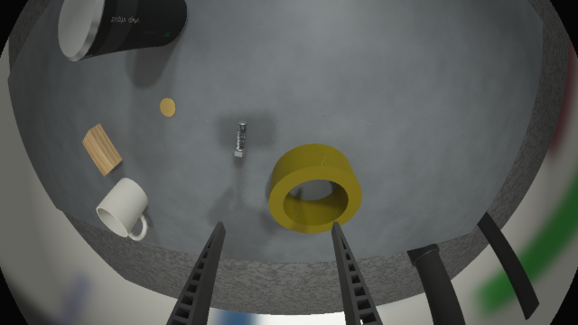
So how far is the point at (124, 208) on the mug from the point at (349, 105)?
36.4 centimeters.
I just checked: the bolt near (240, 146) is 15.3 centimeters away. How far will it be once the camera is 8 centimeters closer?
7.3 centimeters.
